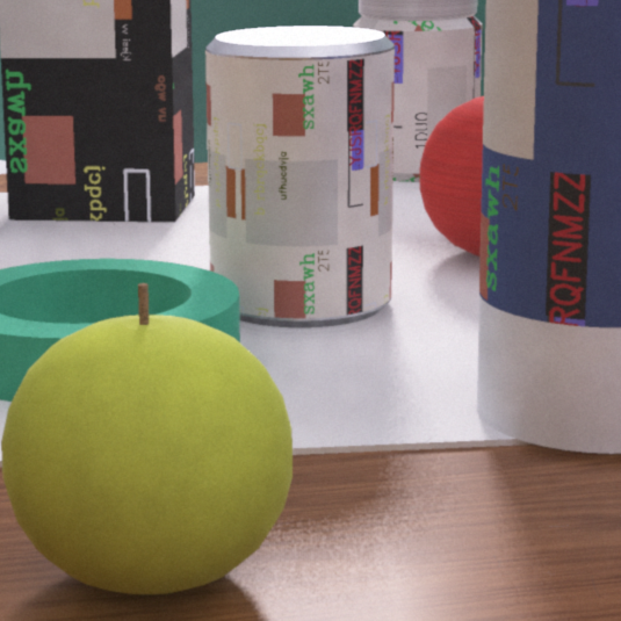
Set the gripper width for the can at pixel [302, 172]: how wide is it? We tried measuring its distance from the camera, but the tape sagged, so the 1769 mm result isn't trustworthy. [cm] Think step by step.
Distance from the camera ~ 64.6 cm
Opposite edges: (208, 177), (392, 177)
Apparent size = 392 - 208 = 184 px
Focal length ~ 1640 px
Actual size = distance from the camera * apparent size / focal length = 64.6 * 184 / 1640 = 7.2 cm
